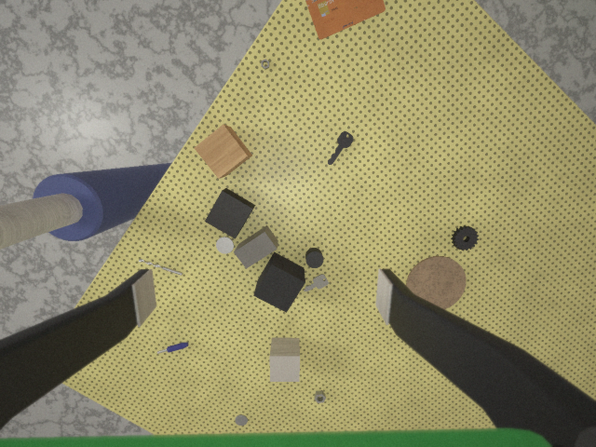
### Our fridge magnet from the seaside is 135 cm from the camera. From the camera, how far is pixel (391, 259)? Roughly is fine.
44 cm.

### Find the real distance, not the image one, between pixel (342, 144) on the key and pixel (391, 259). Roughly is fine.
18 cm.

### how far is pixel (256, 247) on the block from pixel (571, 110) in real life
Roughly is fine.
45 cm.

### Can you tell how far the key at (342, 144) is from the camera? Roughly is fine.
39 cm.

